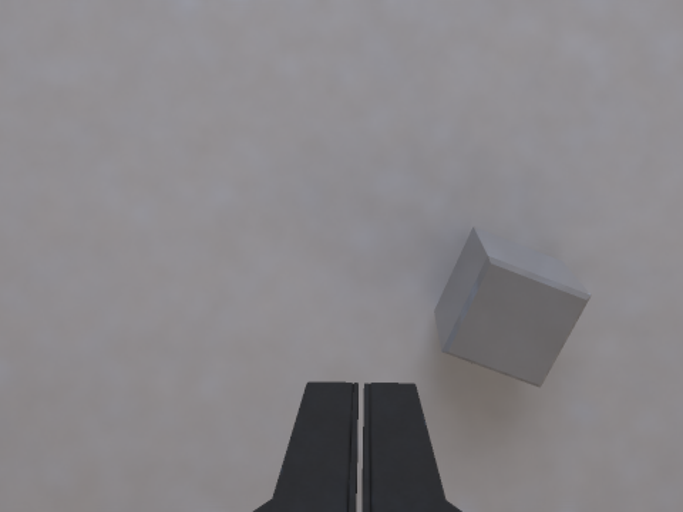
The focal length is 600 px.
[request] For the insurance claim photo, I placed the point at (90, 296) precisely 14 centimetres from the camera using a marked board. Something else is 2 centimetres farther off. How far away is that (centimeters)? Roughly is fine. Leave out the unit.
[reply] 16
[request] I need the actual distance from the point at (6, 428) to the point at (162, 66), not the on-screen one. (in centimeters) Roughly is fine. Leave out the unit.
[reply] 10
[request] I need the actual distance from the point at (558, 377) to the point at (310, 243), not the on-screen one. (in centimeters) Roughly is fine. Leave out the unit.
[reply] 7
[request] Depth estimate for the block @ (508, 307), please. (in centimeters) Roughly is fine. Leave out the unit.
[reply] 11
